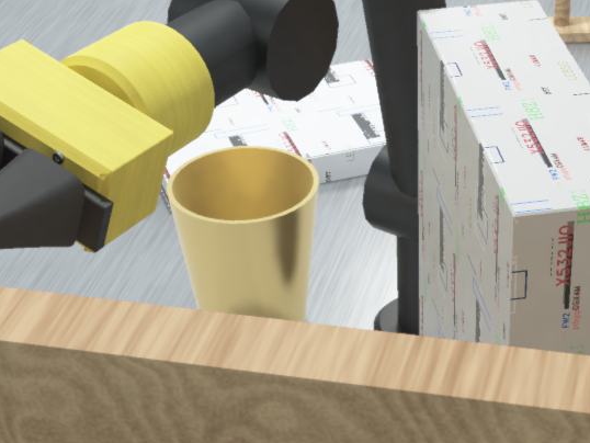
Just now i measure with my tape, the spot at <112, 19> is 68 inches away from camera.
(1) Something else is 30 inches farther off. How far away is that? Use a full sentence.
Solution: That would be 98 inches.
